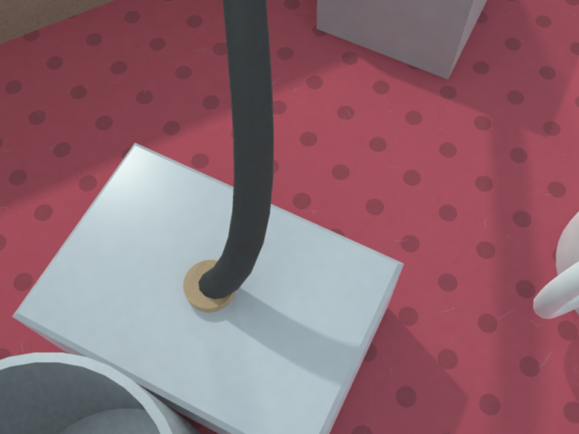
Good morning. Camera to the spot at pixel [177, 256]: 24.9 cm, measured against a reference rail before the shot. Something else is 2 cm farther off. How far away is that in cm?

26.9 cm

